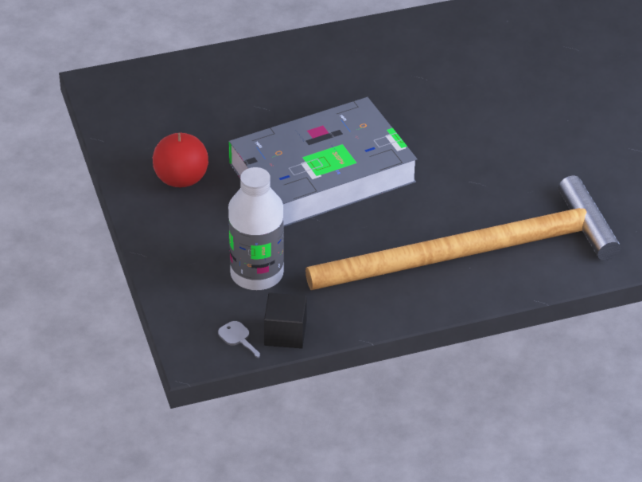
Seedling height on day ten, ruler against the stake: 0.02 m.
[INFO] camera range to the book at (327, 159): 2.23 m
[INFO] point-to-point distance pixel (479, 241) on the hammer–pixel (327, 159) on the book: 0.2 m
